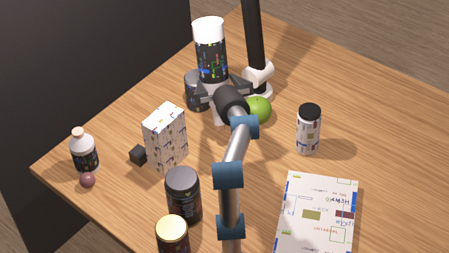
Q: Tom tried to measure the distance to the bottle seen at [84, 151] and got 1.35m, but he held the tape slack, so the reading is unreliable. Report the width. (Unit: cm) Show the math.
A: Distance ≈ 161.8 cm
Opposite edges: (71, 154), (95, 147)
Apparent size = sqrt((95 - 71)^2 + (154 - 147)^2) = 25 px
Focal length ≈ 630 px
Real size = distance * apparent size / focal length = 161.8 * 25 / 630 = 6.4 cm
